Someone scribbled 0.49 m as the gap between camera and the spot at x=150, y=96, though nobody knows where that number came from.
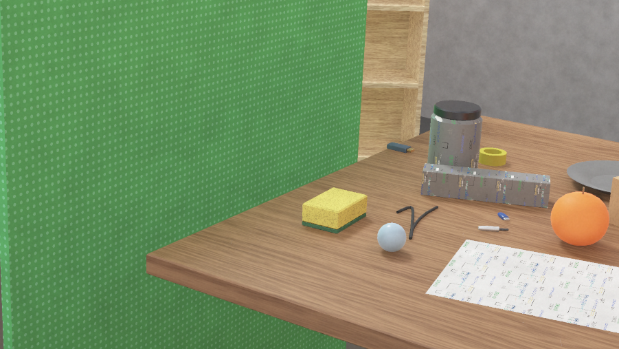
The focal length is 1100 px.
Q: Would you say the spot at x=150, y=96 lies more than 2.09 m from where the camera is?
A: No.
